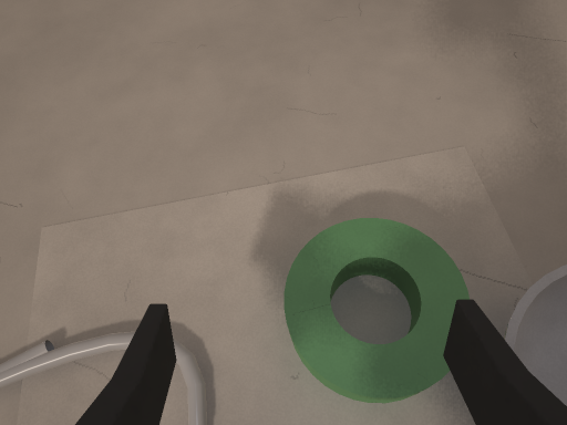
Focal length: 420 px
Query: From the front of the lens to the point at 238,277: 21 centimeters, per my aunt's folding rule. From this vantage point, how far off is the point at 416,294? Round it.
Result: 18 centimeters
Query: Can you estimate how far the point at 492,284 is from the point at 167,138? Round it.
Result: 20 centimeters
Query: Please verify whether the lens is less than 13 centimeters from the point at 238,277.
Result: no
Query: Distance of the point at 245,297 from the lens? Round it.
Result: 20 centimeters
